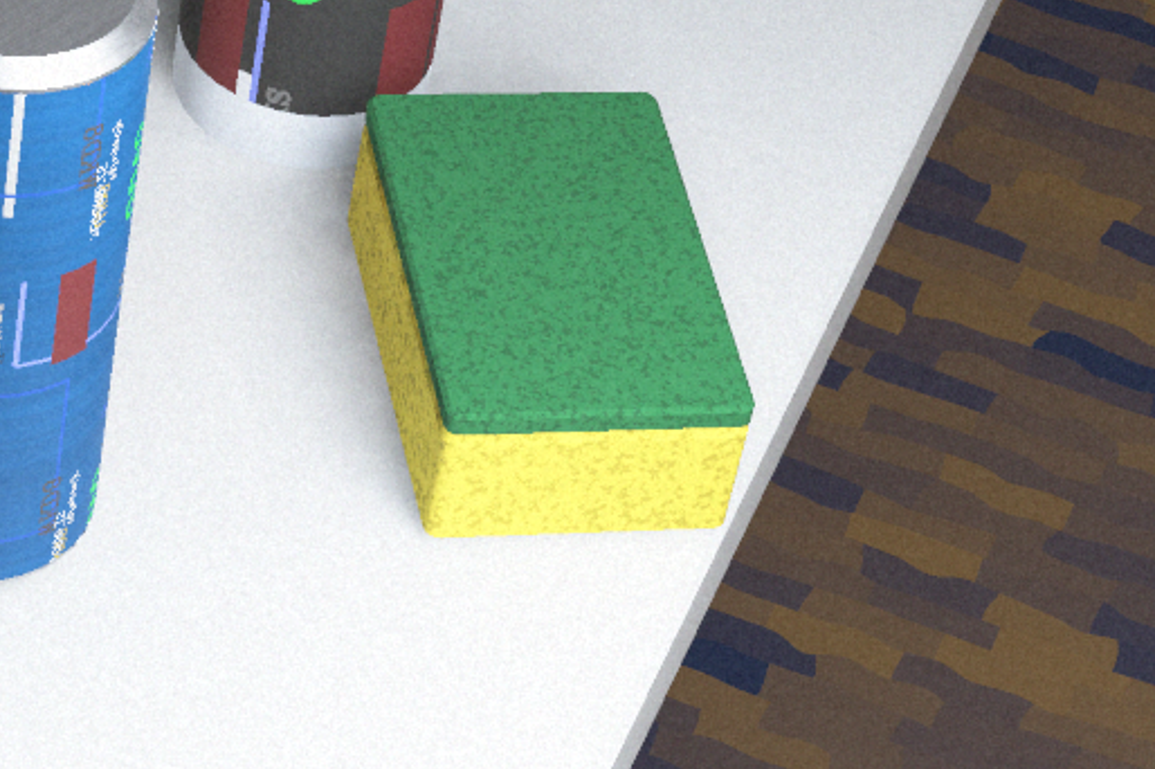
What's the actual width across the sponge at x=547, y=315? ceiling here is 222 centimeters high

7 centimeters.

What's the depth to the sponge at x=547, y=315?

92 centimeters.

